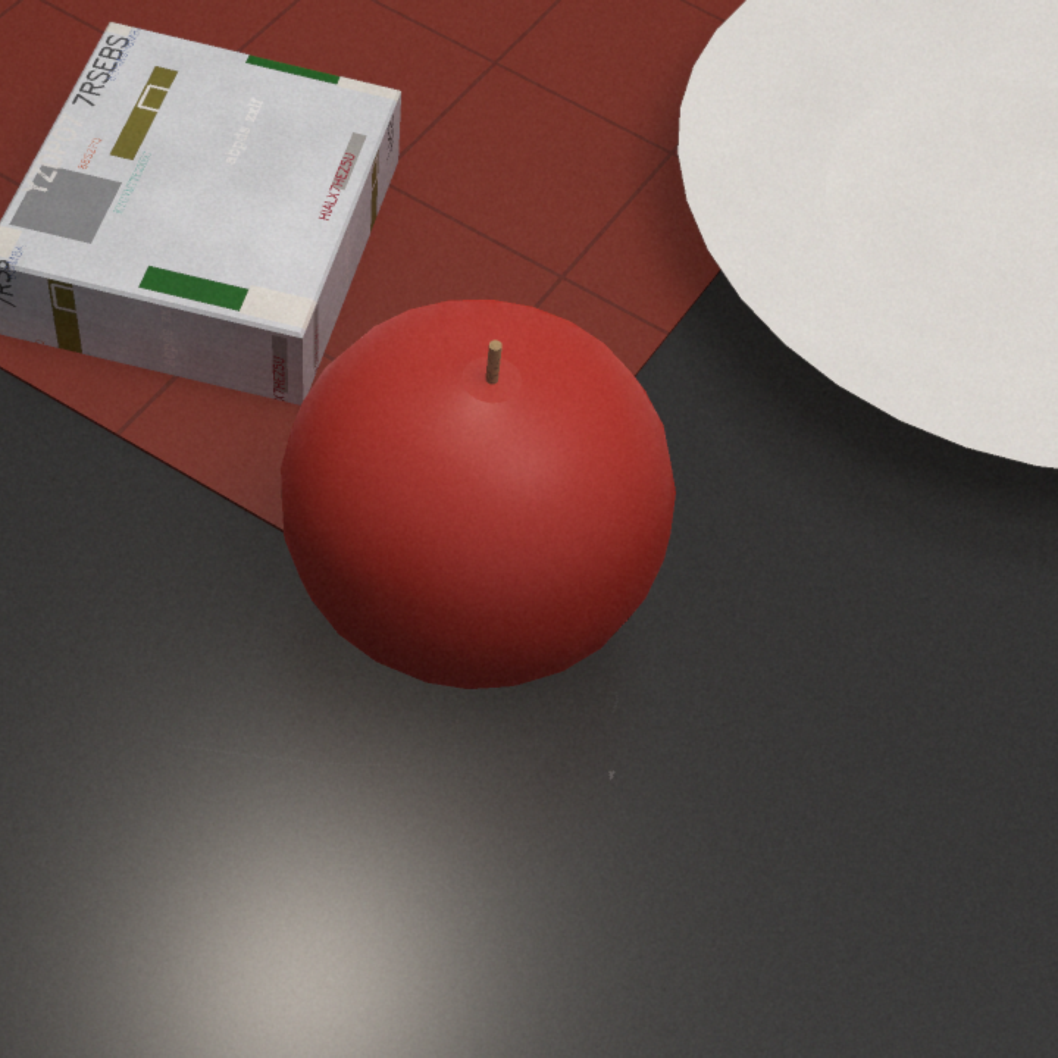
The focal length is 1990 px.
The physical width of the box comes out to 79 mm.
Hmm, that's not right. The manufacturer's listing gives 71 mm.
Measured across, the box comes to 71 mm.
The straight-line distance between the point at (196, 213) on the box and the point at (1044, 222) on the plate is 201 mm.
